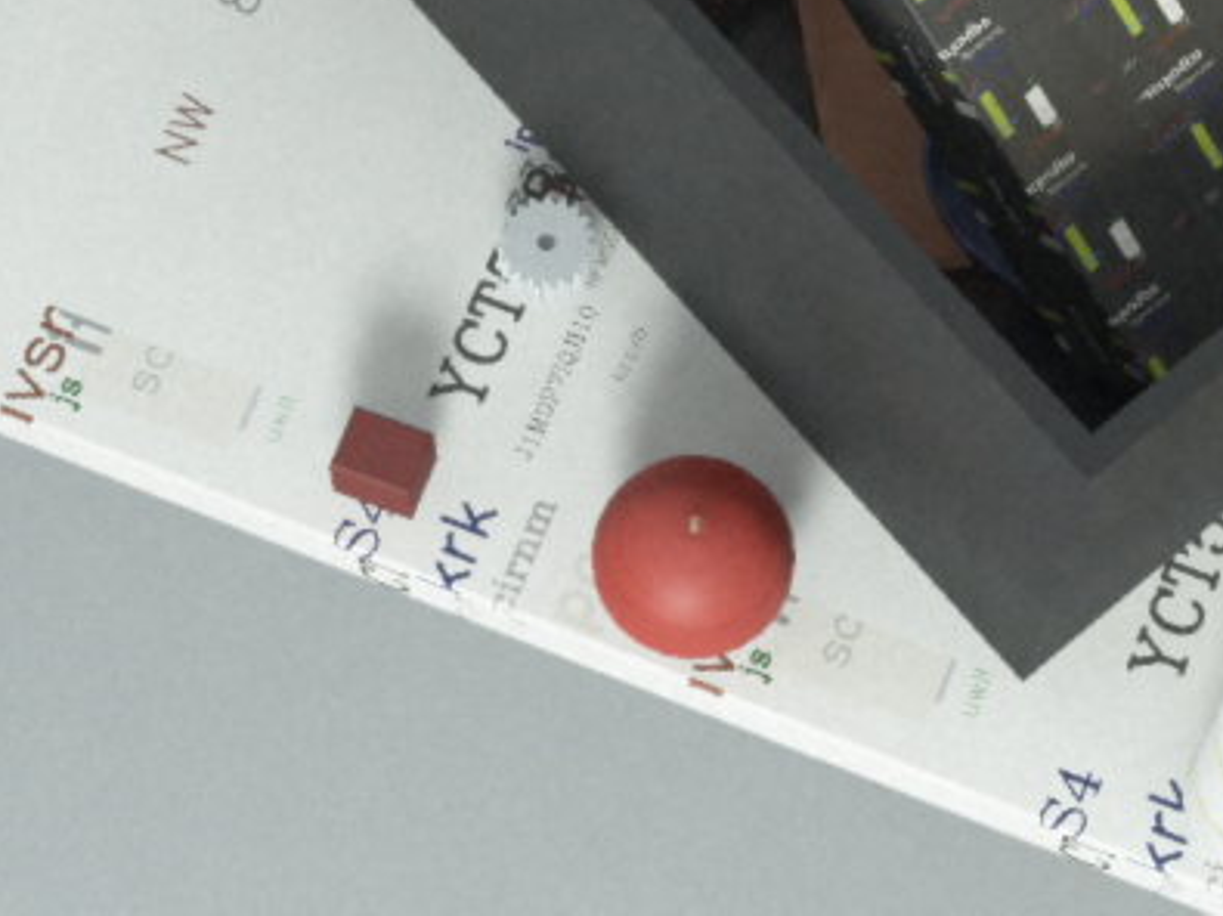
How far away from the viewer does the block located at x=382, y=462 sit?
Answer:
approx. 4.7 feet
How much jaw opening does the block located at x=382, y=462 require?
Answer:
approx. 0.1 feet
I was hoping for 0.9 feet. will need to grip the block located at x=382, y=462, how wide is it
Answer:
approx. 0.1 feet
